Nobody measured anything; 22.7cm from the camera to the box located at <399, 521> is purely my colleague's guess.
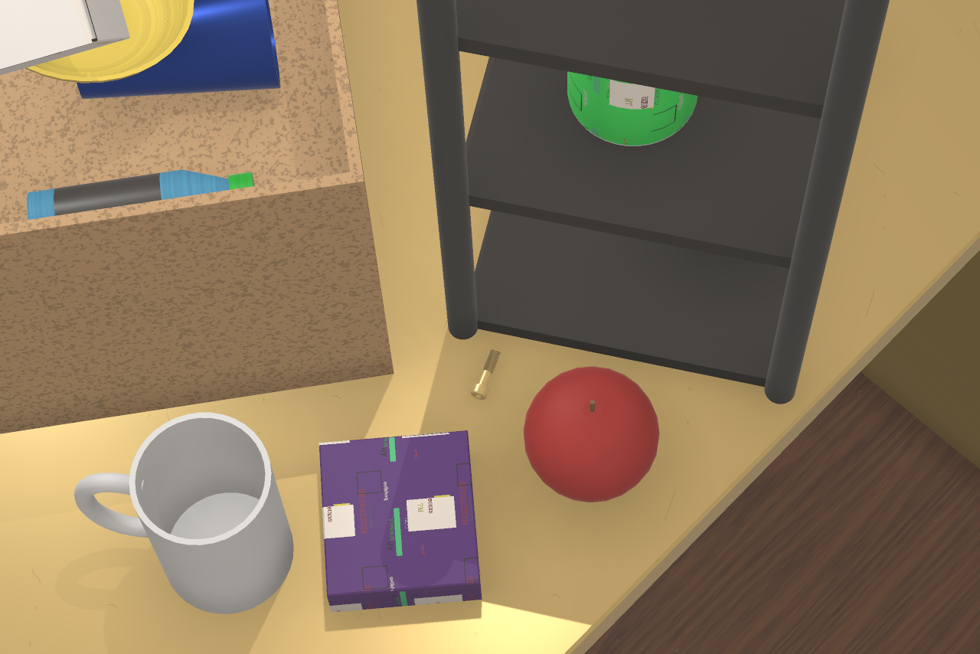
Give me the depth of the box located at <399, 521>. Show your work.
Physical size ≈ 7.9 cm
Opposite edges: (323, 527), (474, 515)
Apparent size = √((474 − 323)² + (527 − 515)²) = 151 px
Focal length ≈ 2270 px
Distance from the camera = focal length × physical size / apparent size = 2270 × 7.9 / 151 = 118.8 cm
